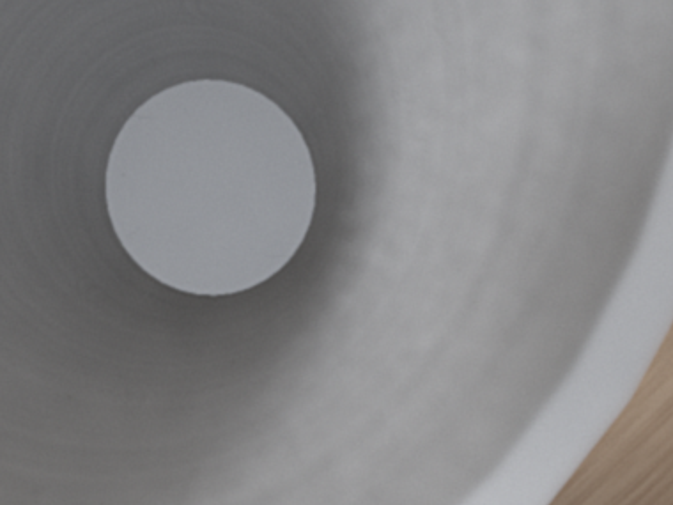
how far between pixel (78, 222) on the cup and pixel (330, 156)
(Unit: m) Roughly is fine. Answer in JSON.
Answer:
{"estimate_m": 0.05}
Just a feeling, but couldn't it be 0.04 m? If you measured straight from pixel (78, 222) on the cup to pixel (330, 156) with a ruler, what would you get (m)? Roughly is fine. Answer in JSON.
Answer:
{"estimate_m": 0.05}
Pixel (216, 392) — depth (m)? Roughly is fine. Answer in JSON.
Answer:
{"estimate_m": 0.07}
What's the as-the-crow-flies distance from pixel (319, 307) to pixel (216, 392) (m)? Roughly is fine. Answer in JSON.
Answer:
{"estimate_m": 0.02}
